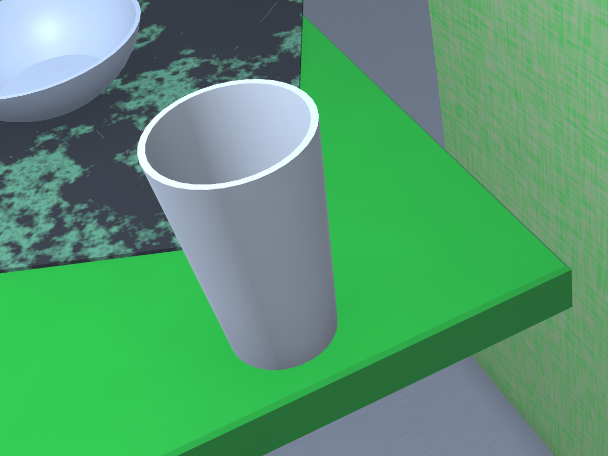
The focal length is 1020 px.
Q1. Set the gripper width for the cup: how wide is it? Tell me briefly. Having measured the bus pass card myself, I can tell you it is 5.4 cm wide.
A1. 6.1 cm or so.

